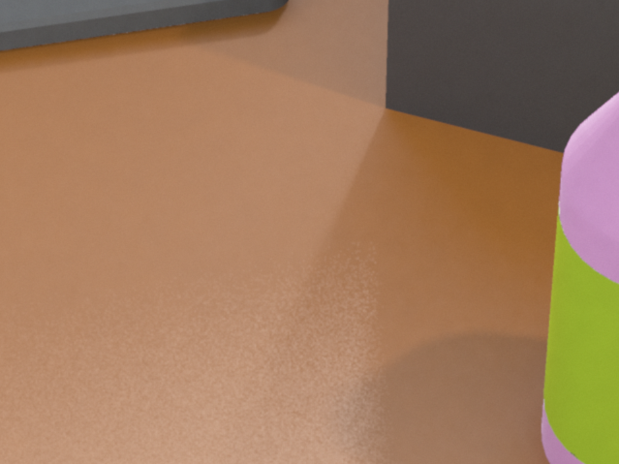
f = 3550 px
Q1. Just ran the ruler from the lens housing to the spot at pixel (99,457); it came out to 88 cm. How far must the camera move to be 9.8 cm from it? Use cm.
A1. 78.2 cm.

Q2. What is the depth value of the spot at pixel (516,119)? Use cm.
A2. About 95.2 cm.

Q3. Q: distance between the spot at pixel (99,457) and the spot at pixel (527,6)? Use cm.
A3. About 16.4 cm.

